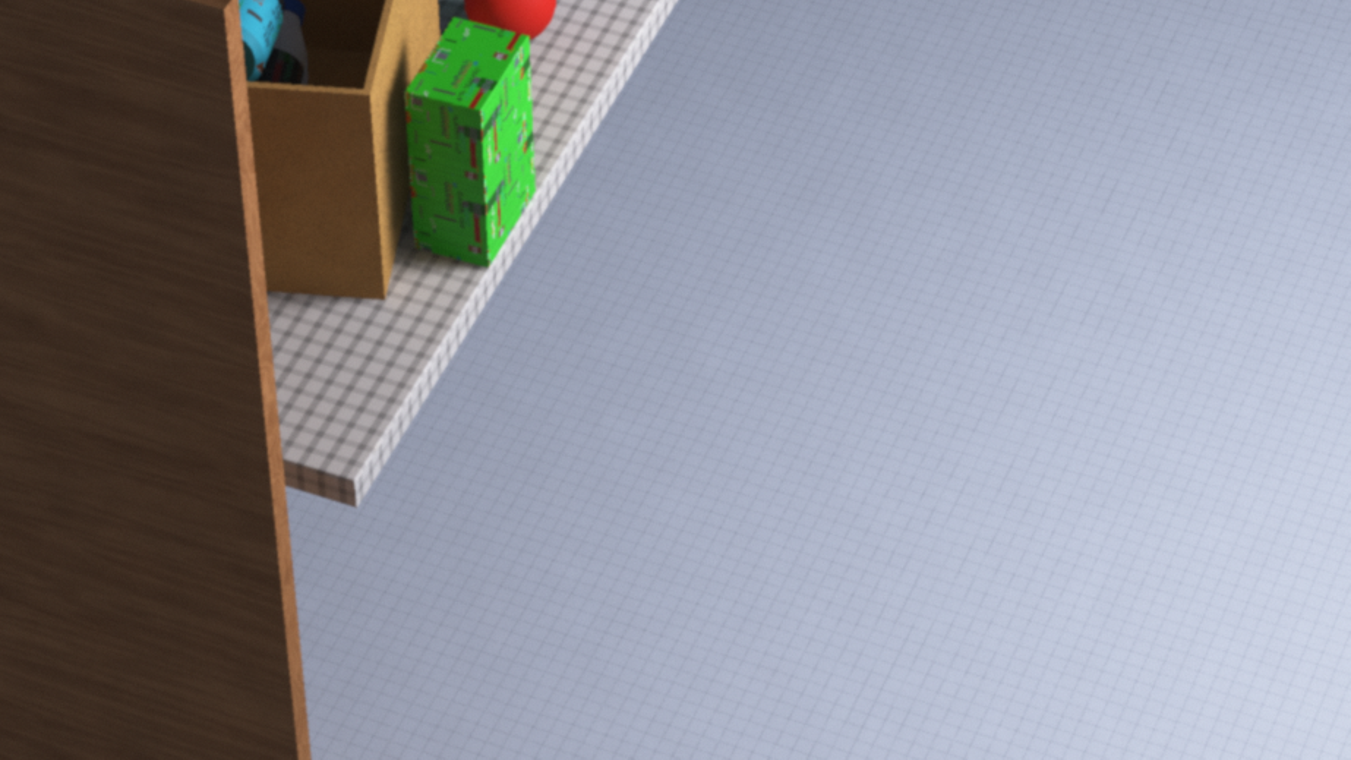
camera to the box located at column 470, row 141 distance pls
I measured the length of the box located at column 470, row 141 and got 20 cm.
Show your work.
Real span = 20.0 cm (as stated)
Edges: (465, 20), (475, 262)
Span in pixels = sqrt((475 - 465)**2 + (262 - 20)**2) = 242 px
Focal length ~ 4590 px
Distance from the camera = focal length * real span / span in pixels = 4590 * 20.0 / 242 = 379.3 cm
